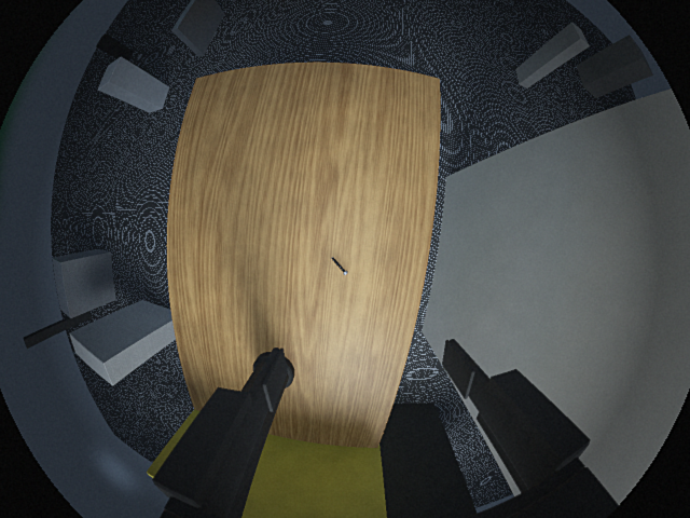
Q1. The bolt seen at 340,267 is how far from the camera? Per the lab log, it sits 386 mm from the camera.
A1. 386 mm

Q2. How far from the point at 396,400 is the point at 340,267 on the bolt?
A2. approximately 1433 mm

